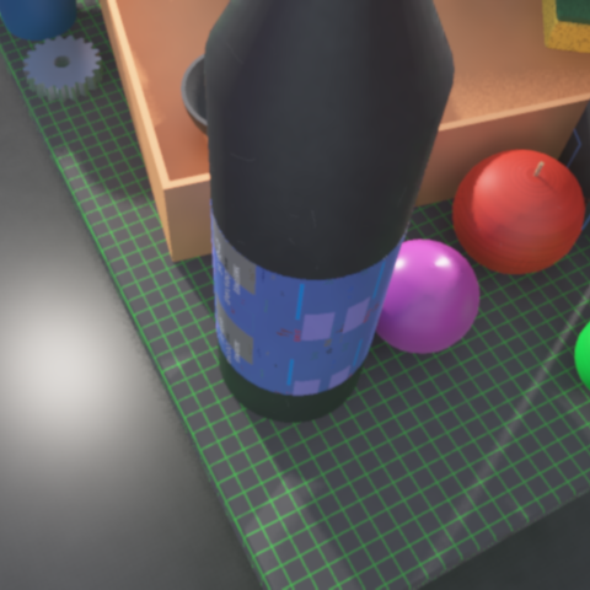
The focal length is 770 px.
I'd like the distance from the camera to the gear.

Around 57.5 cm.

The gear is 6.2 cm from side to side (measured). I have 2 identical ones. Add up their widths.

Going by the figure you gave, it's 12.4 cm.

